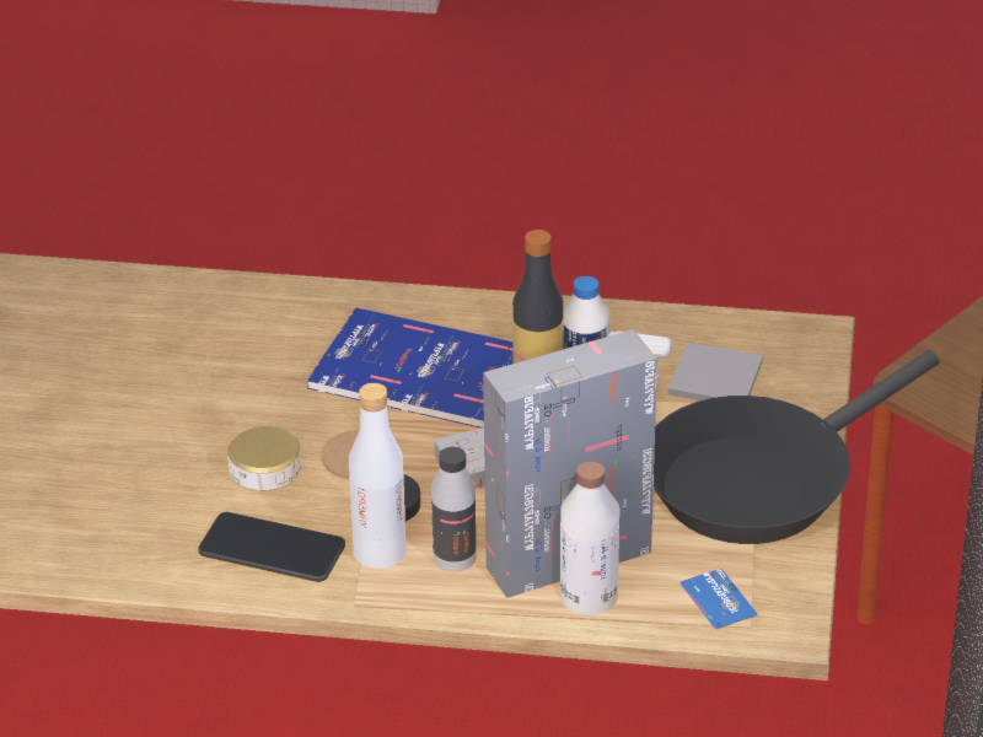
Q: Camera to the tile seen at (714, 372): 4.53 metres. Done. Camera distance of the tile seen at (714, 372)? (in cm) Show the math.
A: Depth = 453.0 cm (as stated)
Answer: 453.0 cm
